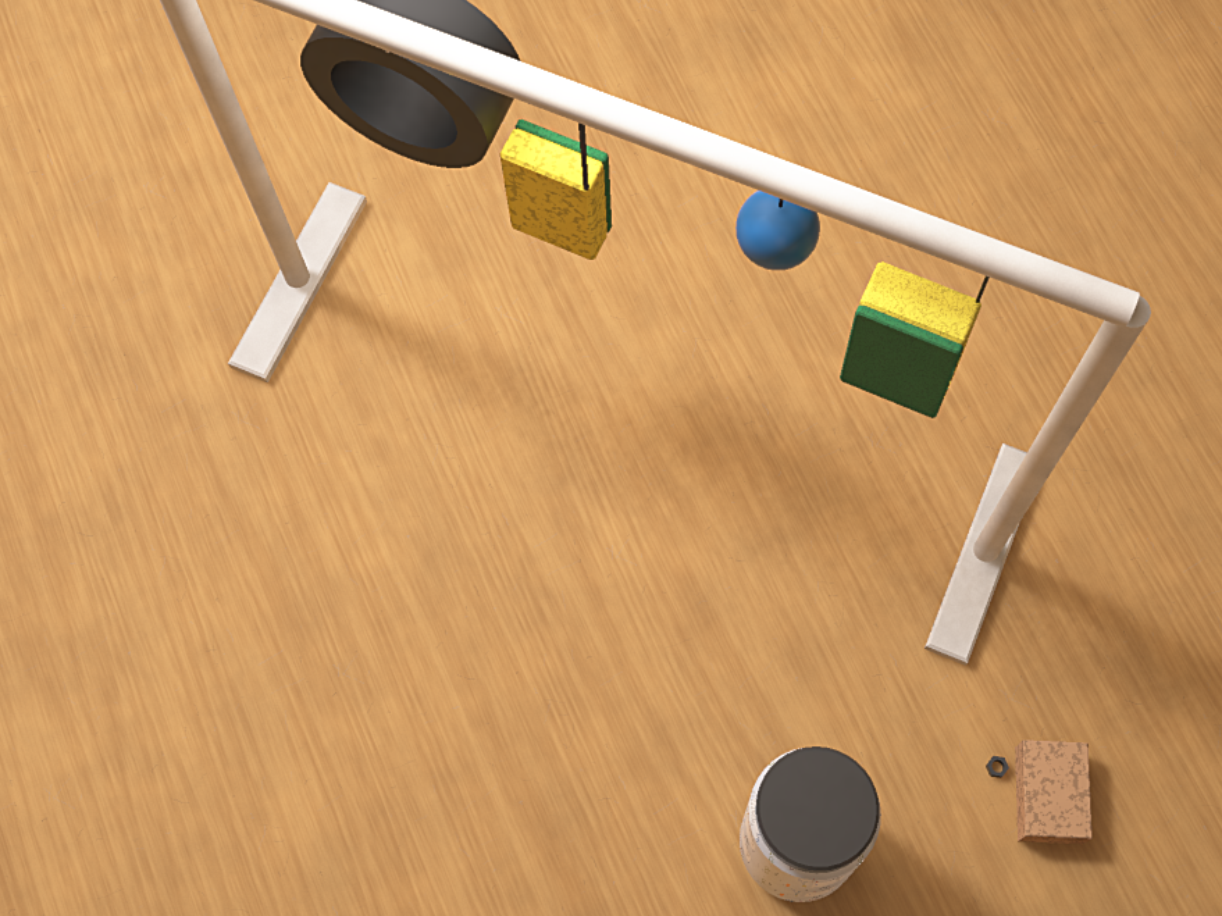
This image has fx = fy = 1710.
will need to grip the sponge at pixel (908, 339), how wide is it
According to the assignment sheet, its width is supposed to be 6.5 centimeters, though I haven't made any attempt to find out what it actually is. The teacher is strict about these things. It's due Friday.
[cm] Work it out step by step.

Distance from the camera ≈ 87.7 cm
Edge pixels: (854, 318), (959, 360)
Size in pixels = √((959 - 854)² + (360 - 318)²) = 113 px
Actual size = distance from the camera · size in pixels / focal length = 87.7 · 113 / 1710 = 5.8 cm
